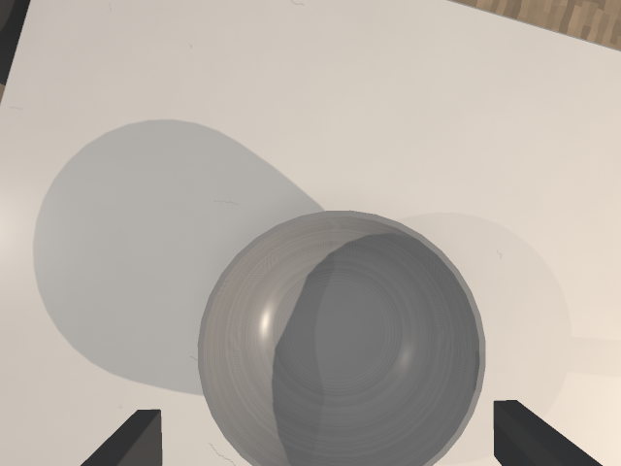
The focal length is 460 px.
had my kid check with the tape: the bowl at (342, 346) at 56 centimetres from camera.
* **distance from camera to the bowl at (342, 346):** 56 centimetres
